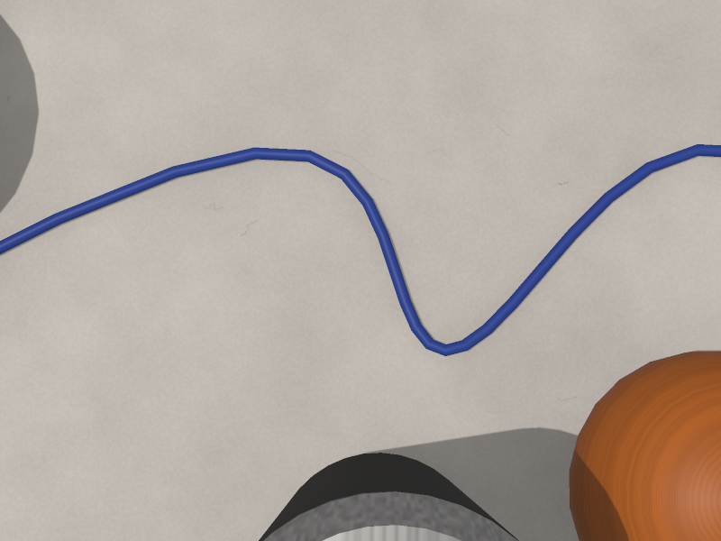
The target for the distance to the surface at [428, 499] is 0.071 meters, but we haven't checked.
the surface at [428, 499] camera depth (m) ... 0.148
